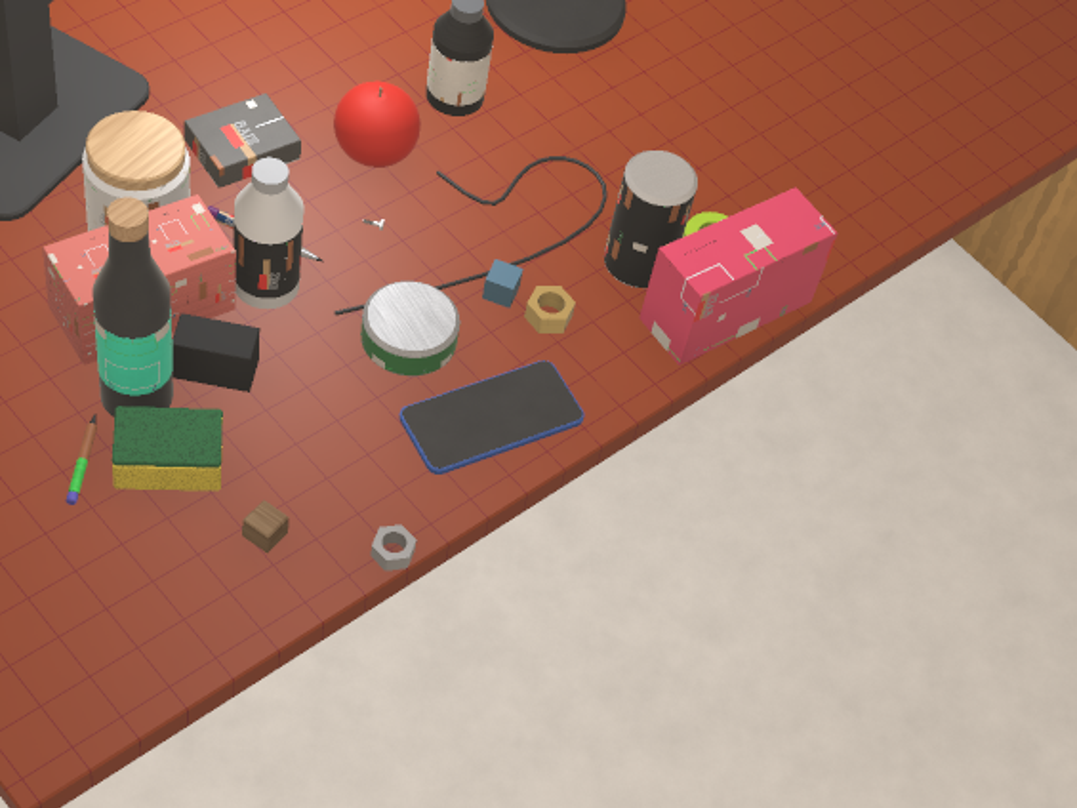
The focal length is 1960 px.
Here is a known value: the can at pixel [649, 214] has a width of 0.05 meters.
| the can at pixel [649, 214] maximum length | 0.1 meters. |
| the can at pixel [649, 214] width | 0.05 meters. |
